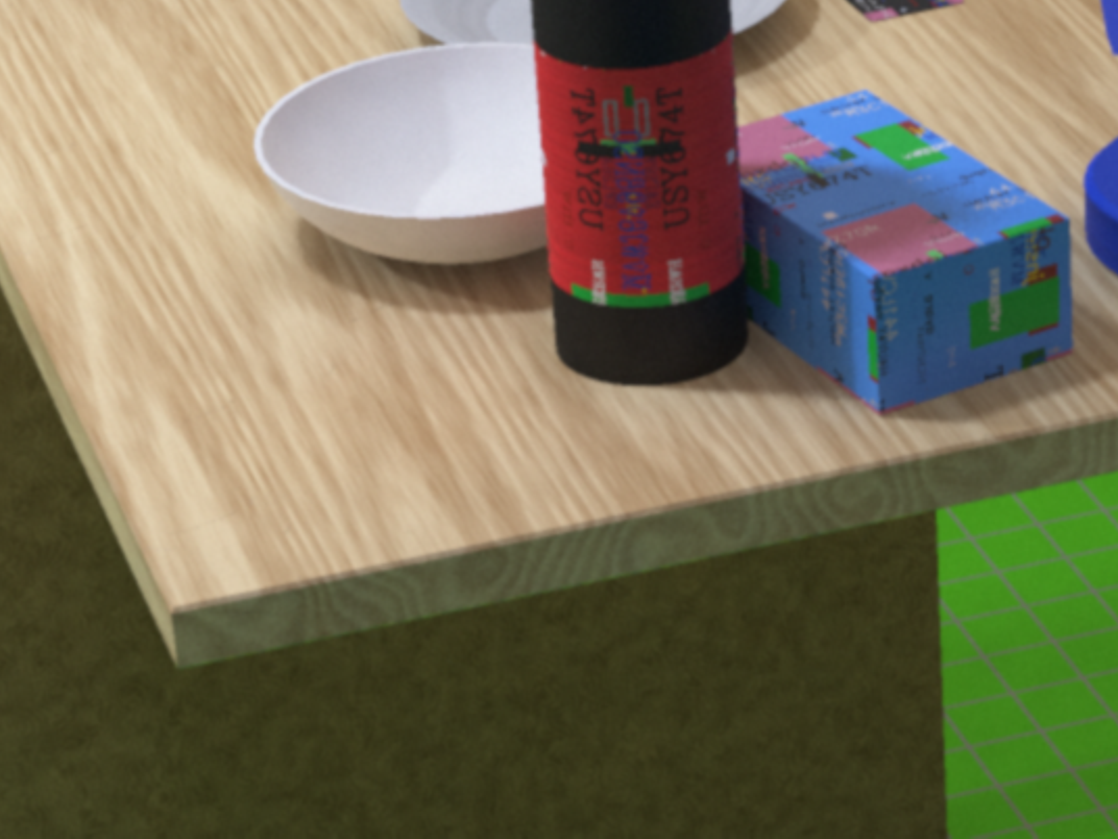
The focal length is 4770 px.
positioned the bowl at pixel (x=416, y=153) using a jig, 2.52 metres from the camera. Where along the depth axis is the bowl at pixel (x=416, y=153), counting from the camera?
Using the given value, 2.52 metres.
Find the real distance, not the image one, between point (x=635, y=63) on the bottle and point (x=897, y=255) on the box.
I get 0.15 metres.
